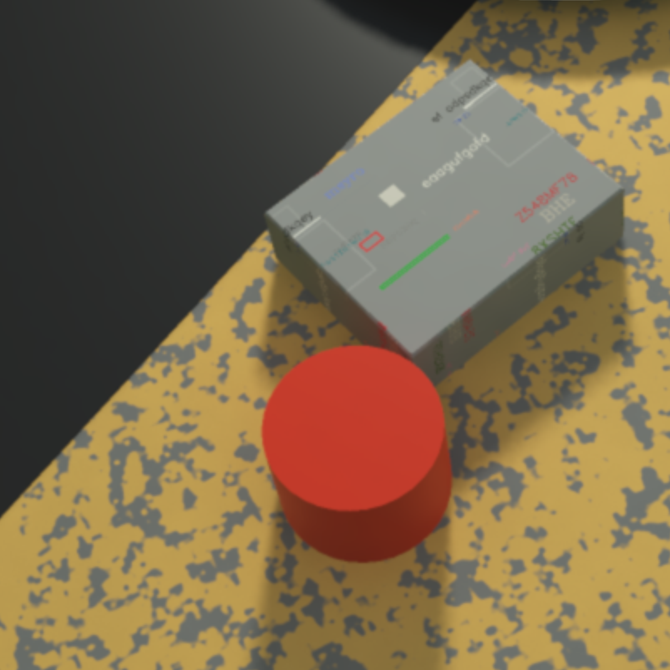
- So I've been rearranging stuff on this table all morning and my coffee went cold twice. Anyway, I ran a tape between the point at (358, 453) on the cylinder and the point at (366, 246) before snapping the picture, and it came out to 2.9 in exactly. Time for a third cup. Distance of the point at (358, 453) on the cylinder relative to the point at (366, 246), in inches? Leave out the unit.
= 2.9
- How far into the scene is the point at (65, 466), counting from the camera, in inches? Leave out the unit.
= 23.1
